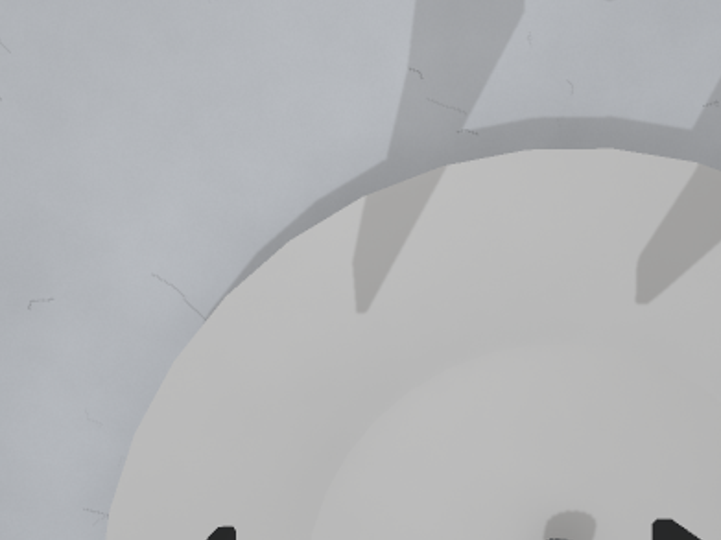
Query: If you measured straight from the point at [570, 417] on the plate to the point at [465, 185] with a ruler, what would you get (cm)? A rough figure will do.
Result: roughly 8 centimeters
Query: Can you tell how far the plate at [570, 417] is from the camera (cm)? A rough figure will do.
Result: roughly 16 centimeters
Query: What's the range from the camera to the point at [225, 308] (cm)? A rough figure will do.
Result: roughly 15 centimeters
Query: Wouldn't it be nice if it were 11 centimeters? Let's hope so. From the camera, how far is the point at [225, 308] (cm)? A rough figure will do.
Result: roughly 15 centimeters
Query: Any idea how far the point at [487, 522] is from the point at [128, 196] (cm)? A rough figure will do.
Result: roughly 14 centimeters
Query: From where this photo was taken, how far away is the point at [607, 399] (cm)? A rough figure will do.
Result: roughly 16 centimeters
